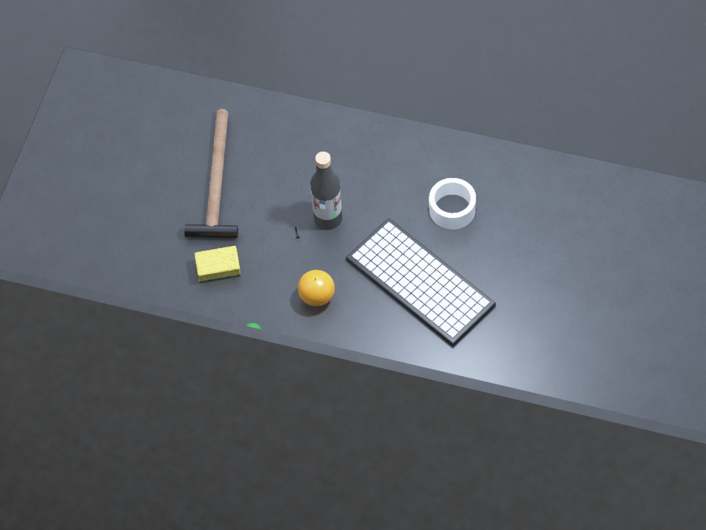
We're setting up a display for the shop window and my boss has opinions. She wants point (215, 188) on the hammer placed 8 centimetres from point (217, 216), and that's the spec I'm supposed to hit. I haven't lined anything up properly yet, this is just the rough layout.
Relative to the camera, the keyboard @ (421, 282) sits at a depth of 418 centimetres.
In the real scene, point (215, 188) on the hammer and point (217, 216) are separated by 6 centimetres, point to point.
